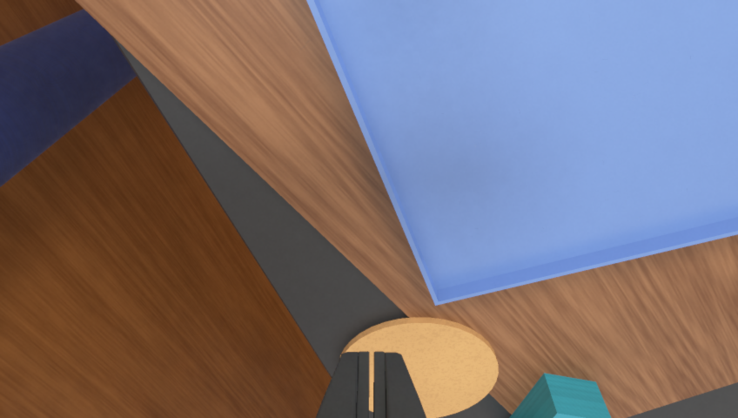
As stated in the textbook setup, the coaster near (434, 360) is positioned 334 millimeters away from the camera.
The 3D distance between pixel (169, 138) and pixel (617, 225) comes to 917 millimeters.
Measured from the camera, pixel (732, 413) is 378 millimeters away.
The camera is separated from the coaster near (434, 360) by 334 millimeters.
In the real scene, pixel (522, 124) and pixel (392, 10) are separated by 83 millimeters, point to point.
